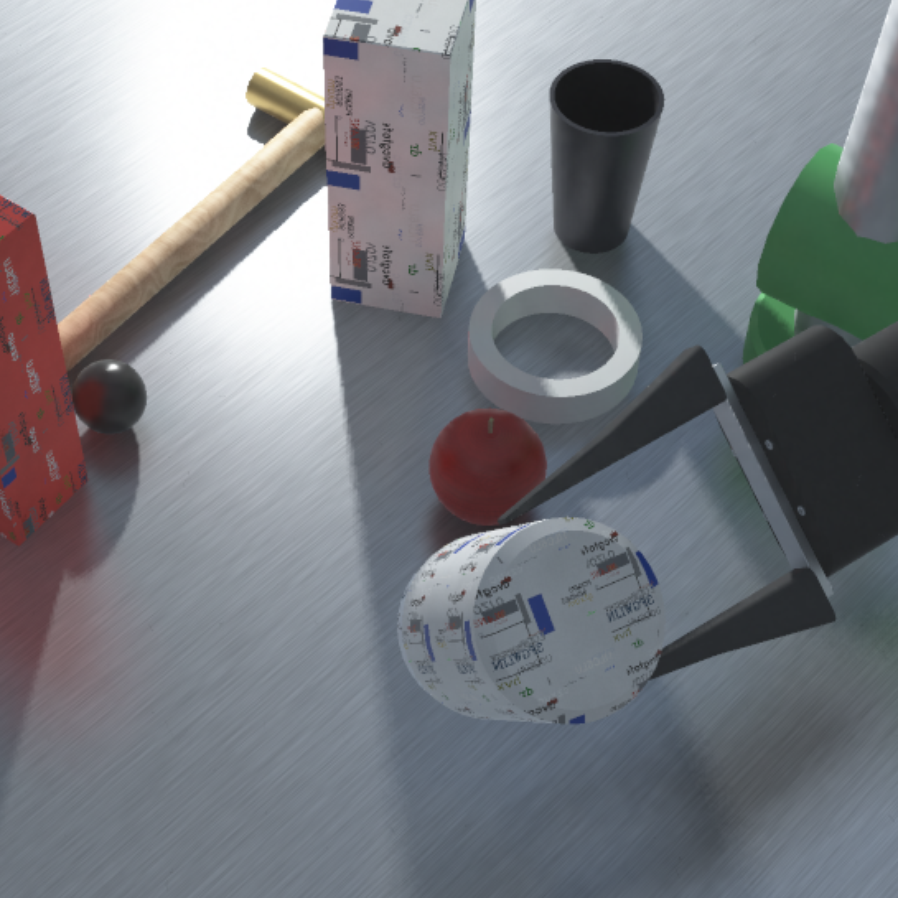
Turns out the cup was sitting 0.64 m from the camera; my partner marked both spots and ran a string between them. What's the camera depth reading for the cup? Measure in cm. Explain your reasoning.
Depth = 64.0 cm (from the question)
There's nothing to calculate: the depth is 64.0 cm.
